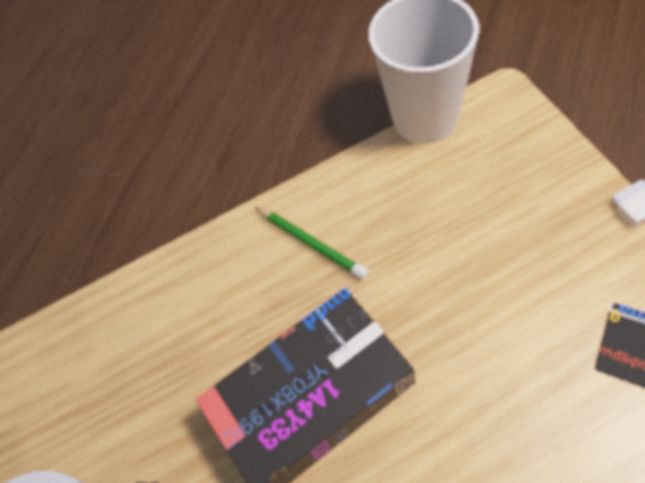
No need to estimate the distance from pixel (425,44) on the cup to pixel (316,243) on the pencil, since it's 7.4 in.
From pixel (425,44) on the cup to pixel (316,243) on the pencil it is 7.4 in.
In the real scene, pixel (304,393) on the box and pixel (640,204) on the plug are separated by 11.3 in, point to point.
